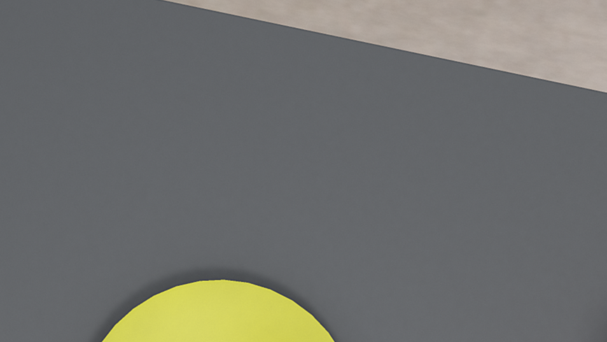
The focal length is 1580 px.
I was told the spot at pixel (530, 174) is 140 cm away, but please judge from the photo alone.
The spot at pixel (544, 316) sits 117 cm from the camera.
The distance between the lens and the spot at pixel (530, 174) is 120 cm.
